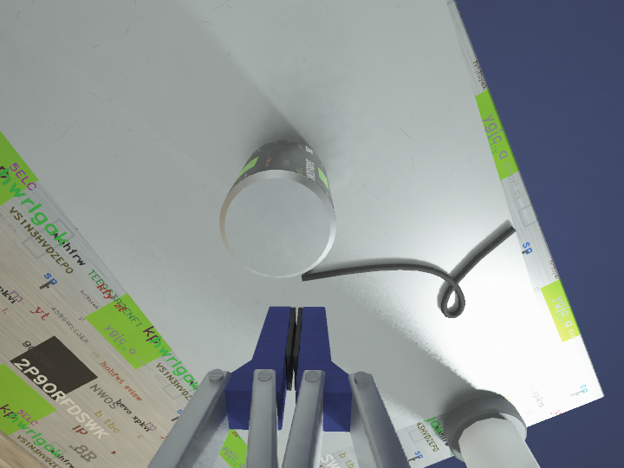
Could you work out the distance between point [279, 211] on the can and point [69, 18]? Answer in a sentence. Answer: The distance from point [279, 211] on the can to point [69, 18] is 225 mm.
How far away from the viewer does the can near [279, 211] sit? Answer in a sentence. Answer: The z-distance from the camera to the can near [279, 211] is 242 mm.
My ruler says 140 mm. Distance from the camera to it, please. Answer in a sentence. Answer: The depth of the can near [279, 211] is 140 mm.
